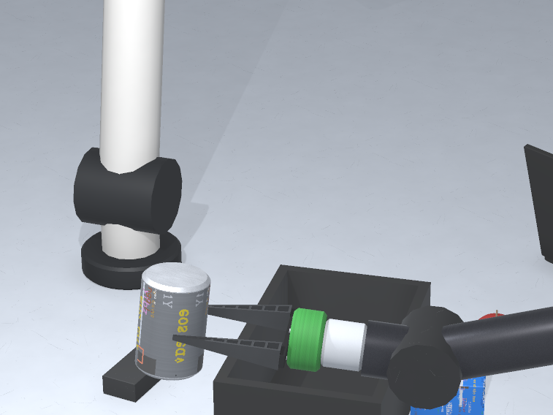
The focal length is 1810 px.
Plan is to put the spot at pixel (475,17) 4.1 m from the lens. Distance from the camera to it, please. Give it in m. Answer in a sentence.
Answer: I'd estimate 3.55 m.
